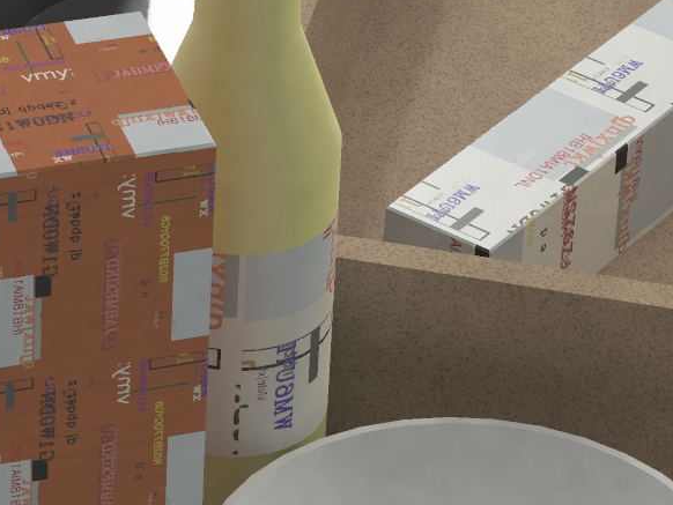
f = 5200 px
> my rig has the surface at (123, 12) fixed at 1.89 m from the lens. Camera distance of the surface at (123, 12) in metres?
1.89
